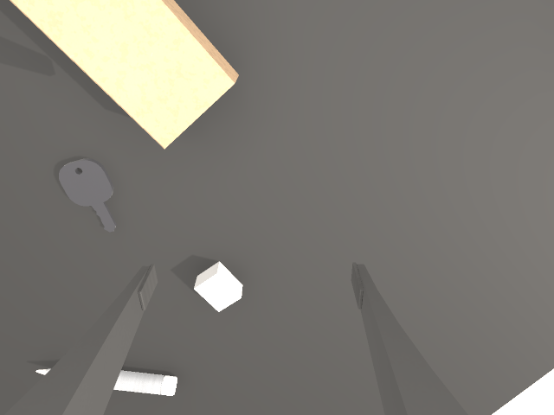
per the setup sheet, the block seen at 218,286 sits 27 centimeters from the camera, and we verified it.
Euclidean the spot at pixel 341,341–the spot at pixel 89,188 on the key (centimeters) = 22.1
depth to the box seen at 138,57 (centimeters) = 18.7
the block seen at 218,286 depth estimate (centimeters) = 27
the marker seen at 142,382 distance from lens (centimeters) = 31.5
